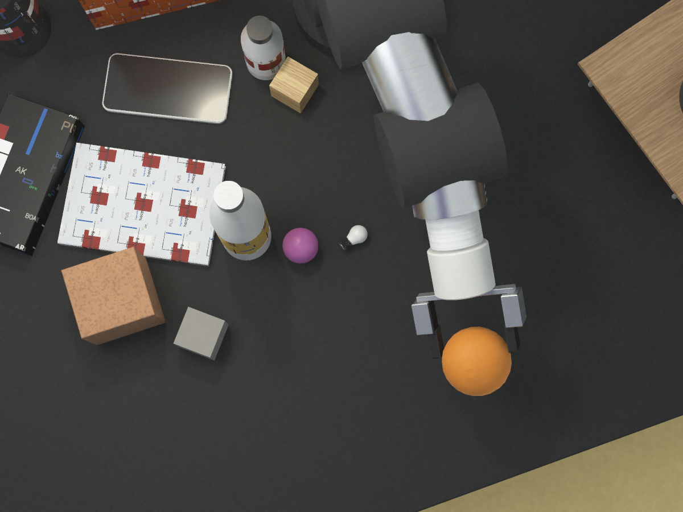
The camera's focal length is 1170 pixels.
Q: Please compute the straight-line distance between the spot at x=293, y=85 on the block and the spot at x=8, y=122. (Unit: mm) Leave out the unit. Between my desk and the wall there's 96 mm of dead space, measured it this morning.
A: 345
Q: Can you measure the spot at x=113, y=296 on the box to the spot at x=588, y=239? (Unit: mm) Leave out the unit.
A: 571
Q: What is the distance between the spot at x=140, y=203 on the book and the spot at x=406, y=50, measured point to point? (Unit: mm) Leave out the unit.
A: 412
